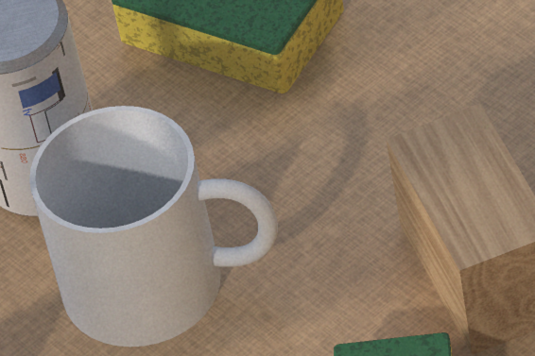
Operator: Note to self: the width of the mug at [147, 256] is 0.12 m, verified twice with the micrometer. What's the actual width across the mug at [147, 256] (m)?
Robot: 0.12
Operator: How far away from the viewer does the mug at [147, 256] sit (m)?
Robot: 1.81
